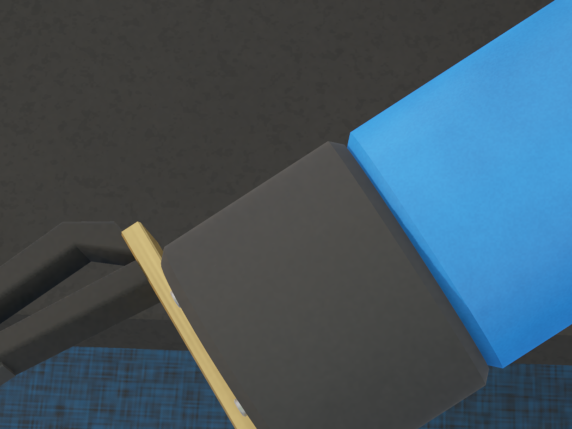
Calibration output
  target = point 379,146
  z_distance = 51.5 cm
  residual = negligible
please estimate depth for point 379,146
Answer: That's 51.5 cm.
